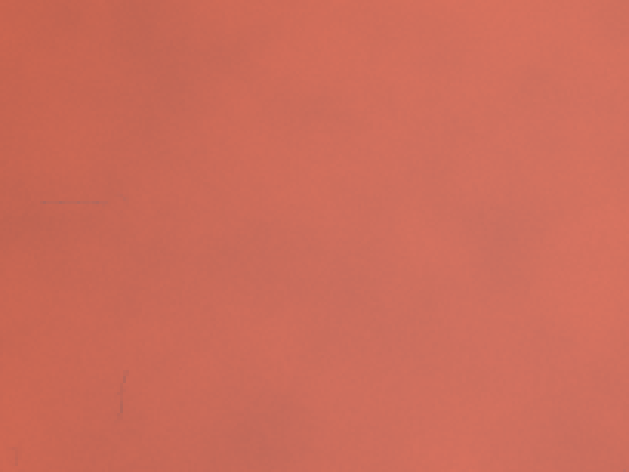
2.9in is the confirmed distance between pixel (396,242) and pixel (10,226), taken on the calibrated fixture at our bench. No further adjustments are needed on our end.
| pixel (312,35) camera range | 11in. |
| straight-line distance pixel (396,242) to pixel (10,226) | 2.9in. |
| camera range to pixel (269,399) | 9.7in. |
